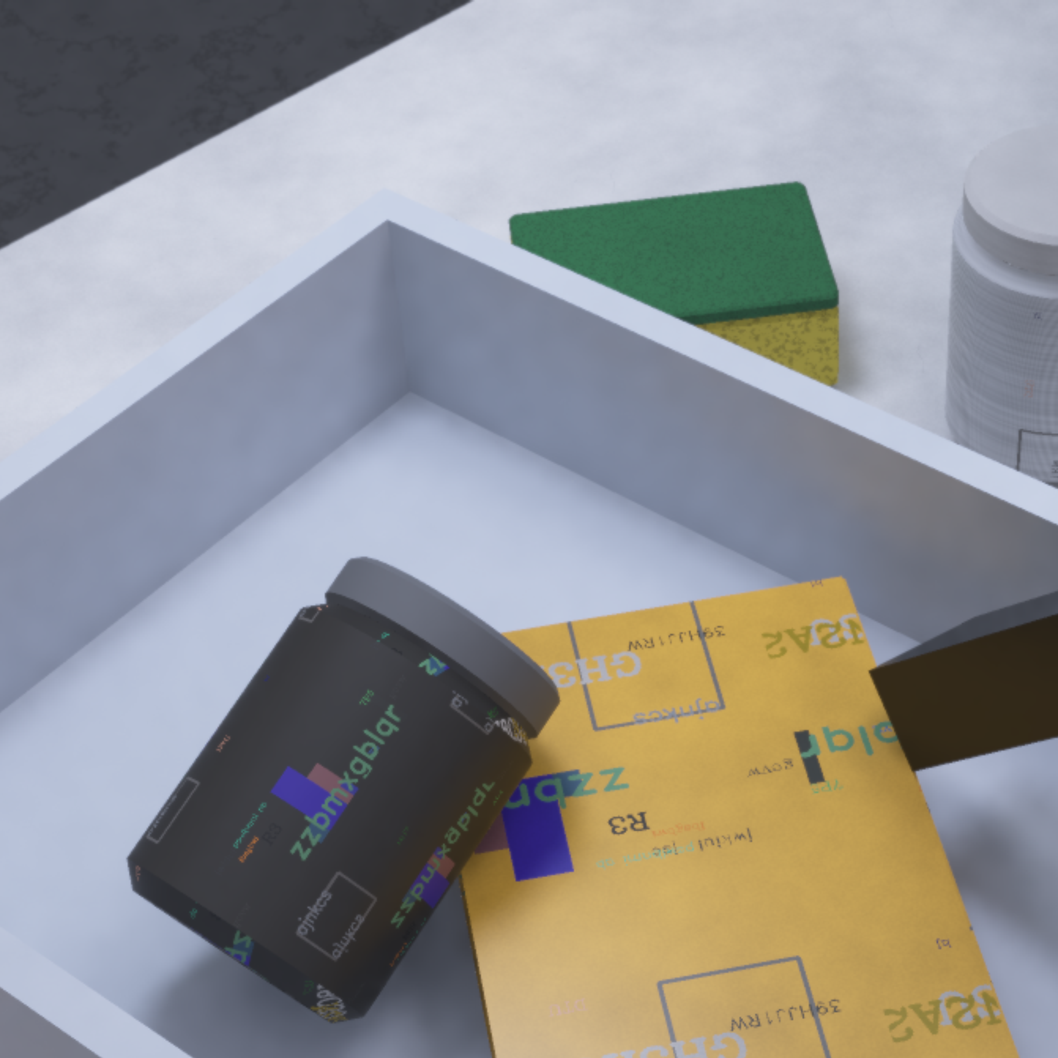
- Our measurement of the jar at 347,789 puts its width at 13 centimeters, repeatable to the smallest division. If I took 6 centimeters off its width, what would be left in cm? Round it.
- That comes to 7 centimeters.
